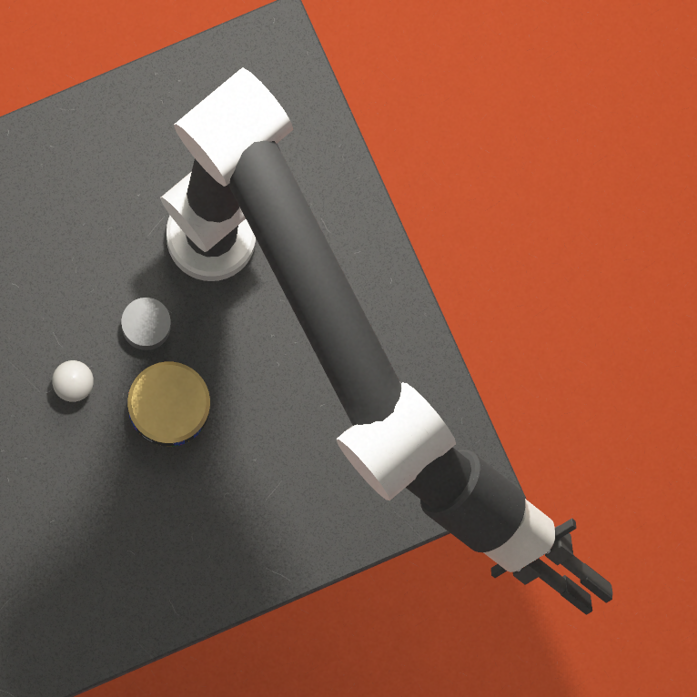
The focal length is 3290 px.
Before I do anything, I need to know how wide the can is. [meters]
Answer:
Approx. 0.08 meters.
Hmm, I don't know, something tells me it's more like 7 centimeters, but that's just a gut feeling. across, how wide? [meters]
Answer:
Approx. 0.08 meters.
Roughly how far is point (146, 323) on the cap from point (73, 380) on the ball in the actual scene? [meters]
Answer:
Approx. 0.1 meters.
